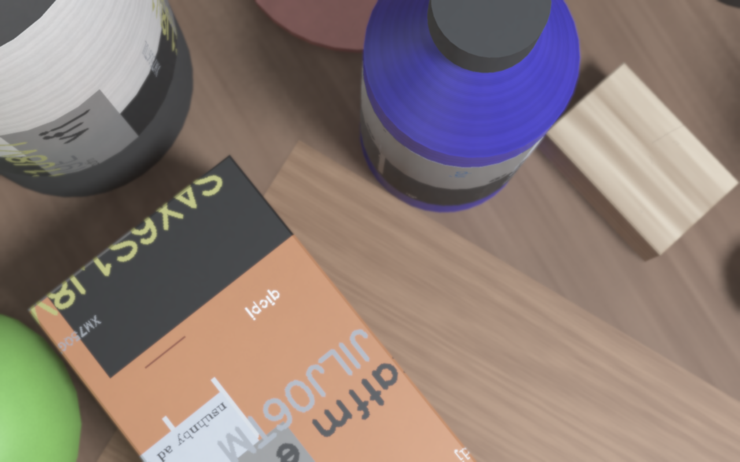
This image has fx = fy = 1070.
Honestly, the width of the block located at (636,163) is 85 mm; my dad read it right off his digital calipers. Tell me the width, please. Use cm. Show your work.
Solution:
Actual size: about 8.5 cm (given)
So the width is 8.5 cm.
